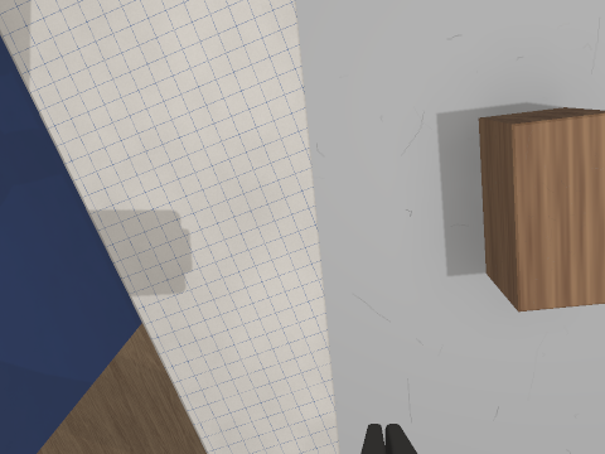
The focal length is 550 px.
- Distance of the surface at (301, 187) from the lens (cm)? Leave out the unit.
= 25.3
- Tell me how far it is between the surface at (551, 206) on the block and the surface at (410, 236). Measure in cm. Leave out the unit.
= 6.9
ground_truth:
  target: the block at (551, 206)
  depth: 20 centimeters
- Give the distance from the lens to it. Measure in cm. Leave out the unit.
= 20
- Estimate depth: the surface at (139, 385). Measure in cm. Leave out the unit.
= 108.1
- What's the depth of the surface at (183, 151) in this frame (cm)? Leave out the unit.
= 25
